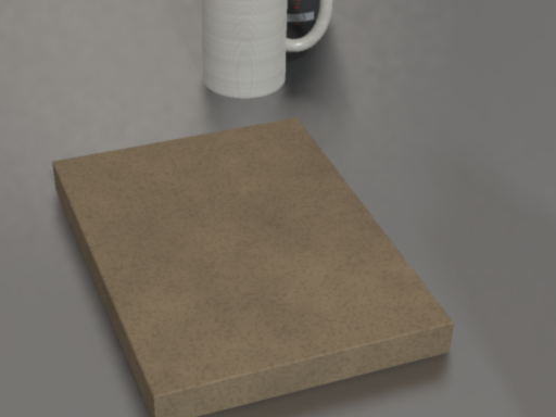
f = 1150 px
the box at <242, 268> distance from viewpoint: 70.1 centimetres.
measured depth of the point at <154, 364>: 63 centimetres.
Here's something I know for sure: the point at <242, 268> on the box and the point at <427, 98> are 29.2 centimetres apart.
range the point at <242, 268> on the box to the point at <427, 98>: 29.2 centimetres.
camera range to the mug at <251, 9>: 87.7 centimetres.
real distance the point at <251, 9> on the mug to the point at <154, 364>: 34.4 centimetres.
